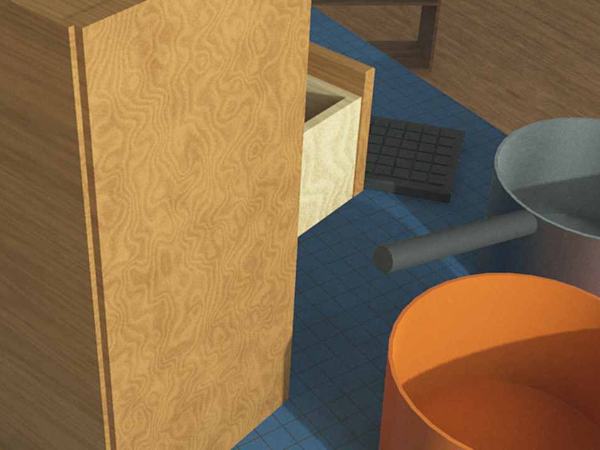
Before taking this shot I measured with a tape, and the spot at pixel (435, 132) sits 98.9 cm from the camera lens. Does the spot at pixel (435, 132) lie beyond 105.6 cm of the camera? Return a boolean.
False
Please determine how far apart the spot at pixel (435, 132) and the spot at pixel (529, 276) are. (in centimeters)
~31.8 cm
